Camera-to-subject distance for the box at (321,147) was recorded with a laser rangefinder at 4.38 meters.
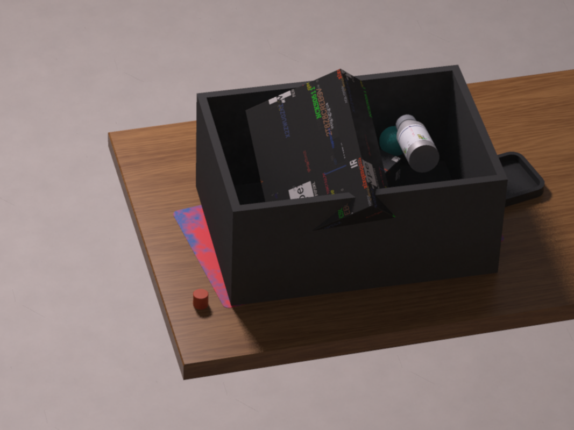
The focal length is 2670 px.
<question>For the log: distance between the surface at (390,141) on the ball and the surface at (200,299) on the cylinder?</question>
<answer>Roughly 0.45 meters</answer>
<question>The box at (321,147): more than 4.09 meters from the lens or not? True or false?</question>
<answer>True</answer>
